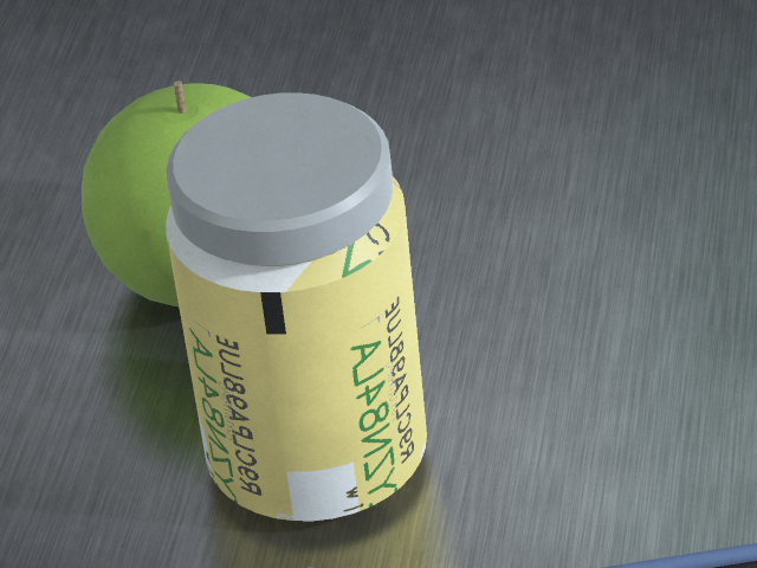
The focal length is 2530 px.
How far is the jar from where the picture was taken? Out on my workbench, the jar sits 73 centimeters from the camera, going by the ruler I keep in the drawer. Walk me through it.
Depth = 73.0 cm (your figure)
Answer: 73.0 cm
